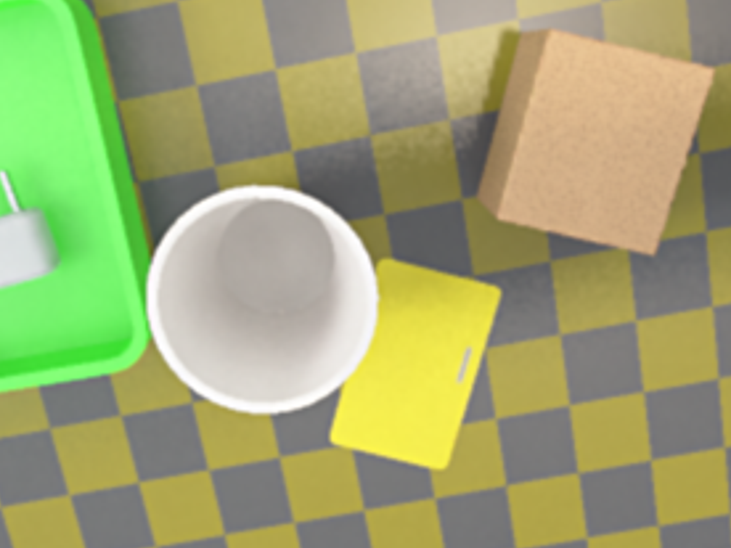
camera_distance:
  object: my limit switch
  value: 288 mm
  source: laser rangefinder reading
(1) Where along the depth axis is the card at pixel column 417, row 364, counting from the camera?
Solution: 465 mm
